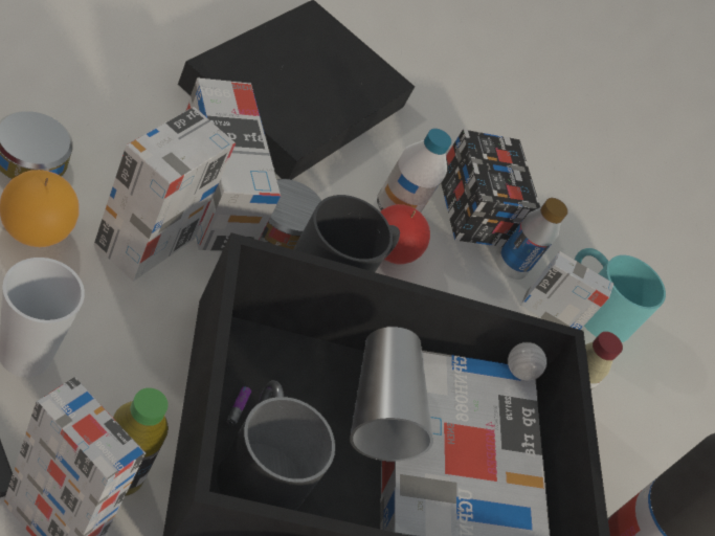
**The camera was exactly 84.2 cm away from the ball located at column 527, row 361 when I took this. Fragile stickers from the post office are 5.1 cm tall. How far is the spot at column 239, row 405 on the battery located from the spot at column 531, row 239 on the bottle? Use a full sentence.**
The segment joining the spot at column 239, row 405 on the battery and the spot at column 531, row 239 on the bottle has a length of 31.4 cm.

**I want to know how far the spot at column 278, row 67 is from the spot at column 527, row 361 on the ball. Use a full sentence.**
The direct distance between the spot at column 527, row 361 on the ball and the spot at column 278, row 67 works out to 37 cm.

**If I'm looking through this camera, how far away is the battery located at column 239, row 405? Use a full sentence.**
The range from the camera to the battery located at column 239, row 405 is 81.2 cm.

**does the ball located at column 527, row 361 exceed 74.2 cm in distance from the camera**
Yes.

